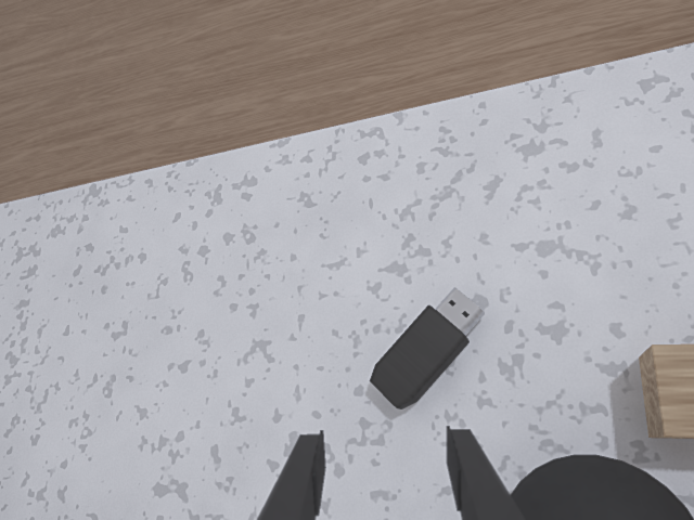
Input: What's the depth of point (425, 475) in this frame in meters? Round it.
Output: About 0.2 meters.
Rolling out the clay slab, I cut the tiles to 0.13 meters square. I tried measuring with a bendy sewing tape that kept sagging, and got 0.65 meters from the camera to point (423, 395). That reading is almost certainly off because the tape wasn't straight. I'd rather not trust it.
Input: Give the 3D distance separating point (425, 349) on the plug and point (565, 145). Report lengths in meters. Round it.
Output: About 0.1 meters.
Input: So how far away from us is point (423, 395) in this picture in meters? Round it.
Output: About 0.21 meters.
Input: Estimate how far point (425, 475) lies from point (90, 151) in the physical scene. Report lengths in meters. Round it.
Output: About 1.34 meters.
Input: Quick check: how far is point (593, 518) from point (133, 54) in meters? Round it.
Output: About 1.5 meters.
